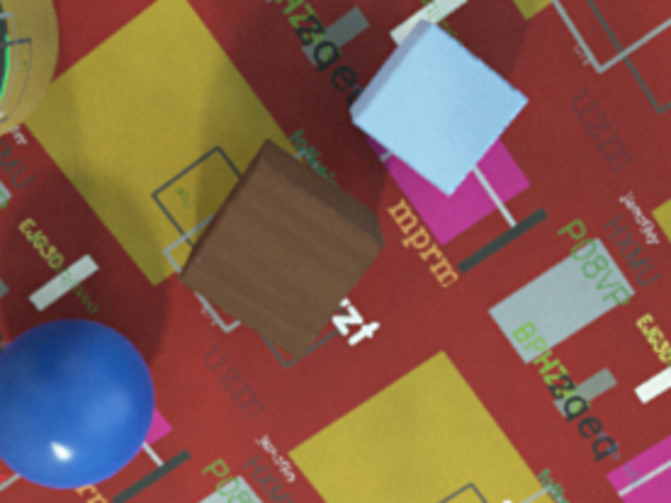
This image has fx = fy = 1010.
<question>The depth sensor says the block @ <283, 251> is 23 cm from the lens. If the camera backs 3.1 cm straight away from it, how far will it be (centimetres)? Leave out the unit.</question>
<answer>26.1</answer>
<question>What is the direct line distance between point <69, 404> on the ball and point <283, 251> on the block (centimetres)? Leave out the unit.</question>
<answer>6.1</answer>
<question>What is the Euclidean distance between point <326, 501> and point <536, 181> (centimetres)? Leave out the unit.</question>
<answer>10.6</answer>
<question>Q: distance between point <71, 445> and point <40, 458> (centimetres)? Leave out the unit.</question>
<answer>0.8</answer>
